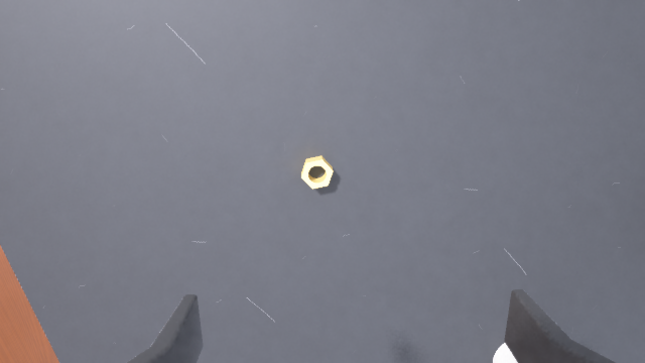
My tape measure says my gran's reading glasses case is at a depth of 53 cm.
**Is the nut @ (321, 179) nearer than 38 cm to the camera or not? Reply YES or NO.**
YES

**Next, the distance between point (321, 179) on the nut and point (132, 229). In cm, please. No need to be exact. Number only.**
14

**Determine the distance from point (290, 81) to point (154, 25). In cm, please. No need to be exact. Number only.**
9

